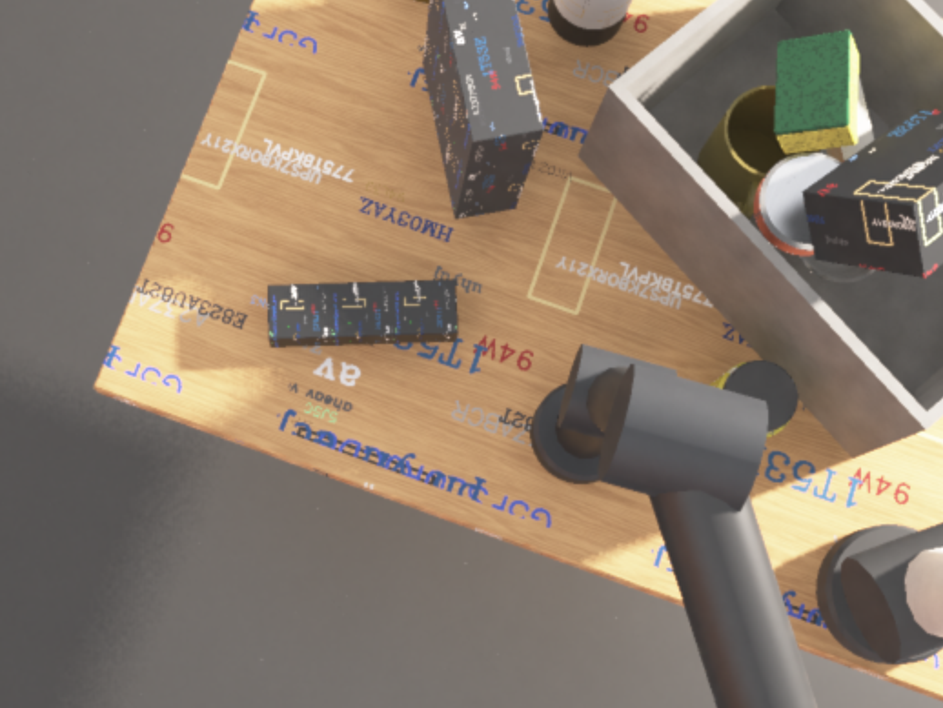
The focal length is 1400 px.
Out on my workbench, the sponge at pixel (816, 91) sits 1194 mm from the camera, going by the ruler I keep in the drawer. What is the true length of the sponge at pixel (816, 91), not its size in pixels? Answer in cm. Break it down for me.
Distance from the camera: about 119.4 cm (as stated)
Endpoints: (815, 35), (815, 148)
Apparent size = 148 - 35 = 113 px
Real size = distance from the camera * apparent size / focal length = 119.4 * 113 / 1400 = 9.6 cm
